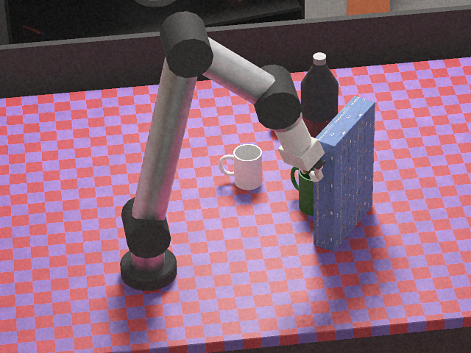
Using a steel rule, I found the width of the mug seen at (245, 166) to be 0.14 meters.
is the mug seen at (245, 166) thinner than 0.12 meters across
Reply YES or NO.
NO
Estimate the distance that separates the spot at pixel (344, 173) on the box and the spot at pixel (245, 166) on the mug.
approx. 0.43 meters
